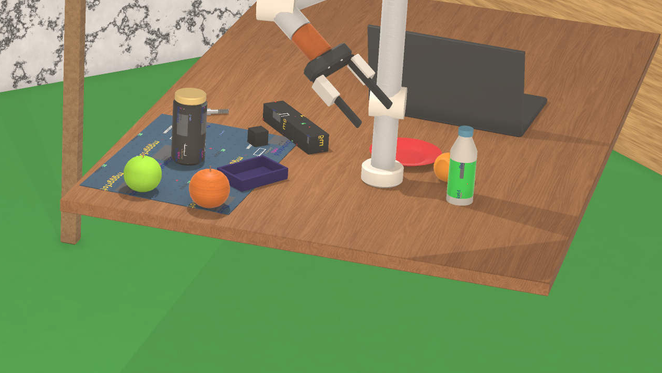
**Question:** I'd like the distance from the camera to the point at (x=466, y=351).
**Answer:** 6.04 m

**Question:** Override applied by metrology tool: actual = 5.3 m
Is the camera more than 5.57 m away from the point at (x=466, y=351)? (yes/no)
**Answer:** no

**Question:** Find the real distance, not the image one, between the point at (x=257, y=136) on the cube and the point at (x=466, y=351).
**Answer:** 1.24 m

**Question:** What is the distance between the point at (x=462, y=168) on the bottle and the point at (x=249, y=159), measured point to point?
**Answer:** 0.39 m

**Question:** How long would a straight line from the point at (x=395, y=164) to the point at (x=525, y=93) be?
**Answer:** 0.52 m

